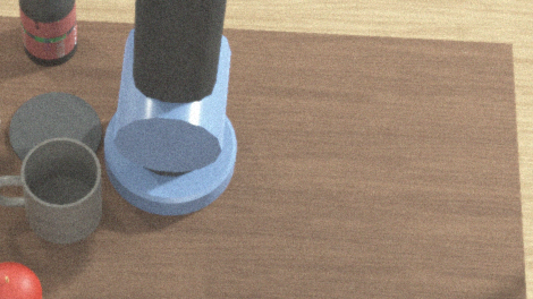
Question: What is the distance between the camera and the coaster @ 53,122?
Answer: 5.3 feet

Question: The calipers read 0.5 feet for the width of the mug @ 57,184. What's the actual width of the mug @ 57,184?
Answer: 0.5 feet

